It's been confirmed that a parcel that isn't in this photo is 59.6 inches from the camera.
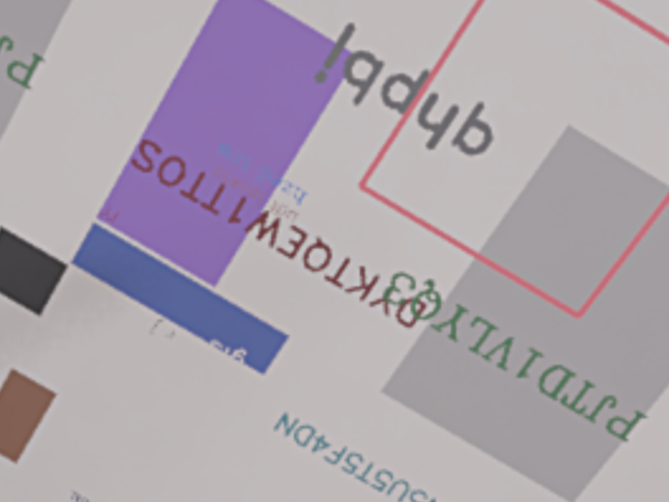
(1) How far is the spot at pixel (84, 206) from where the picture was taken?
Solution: Looks like 7.9 inches.
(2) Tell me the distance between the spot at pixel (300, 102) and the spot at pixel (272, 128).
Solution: About 0.2 inches, straight-line.
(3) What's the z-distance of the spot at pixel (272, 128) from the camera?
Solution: Around 7.7 inches.
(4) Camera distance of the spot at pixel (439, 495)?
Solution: Its depth is about 8.4 inches.
